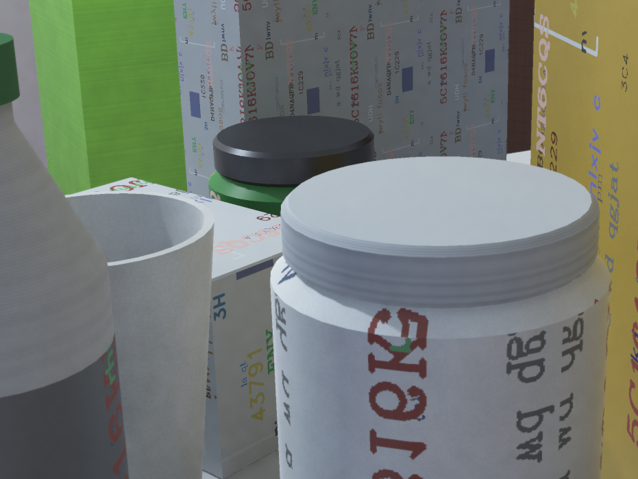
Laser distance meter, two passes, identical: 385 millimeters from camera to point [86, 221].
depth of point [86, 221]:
385 millimeters.
